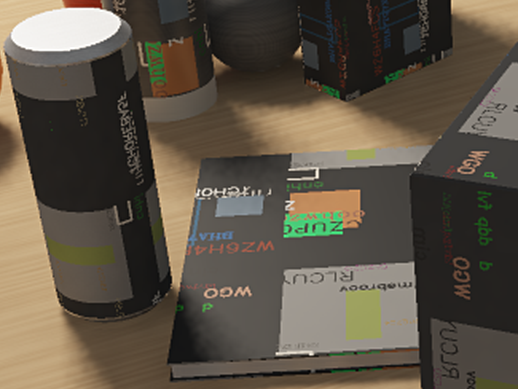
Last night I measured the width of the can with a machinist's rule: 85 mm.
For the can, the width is 85 mm.
